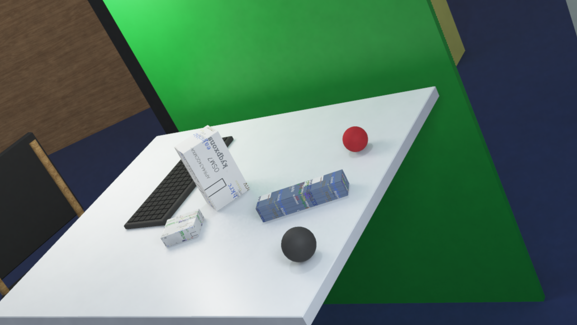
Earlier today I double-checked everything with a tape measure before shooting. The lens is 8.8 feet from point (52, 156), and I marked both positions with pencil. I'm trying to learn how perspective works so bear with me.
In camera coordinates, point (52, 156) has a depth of 8.8 feet.
